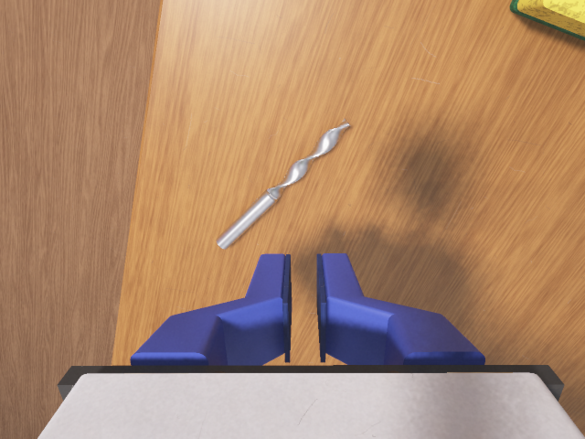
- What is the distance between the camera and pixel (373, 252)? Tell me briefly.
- 0.242 meters, roughly.
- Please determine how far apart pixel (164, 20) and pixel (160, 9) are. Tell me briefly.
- Looks like 0.005 meters.
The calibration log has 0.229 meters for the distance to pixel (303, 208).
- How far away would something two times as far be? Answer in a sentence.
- That would be 0.458 meters.
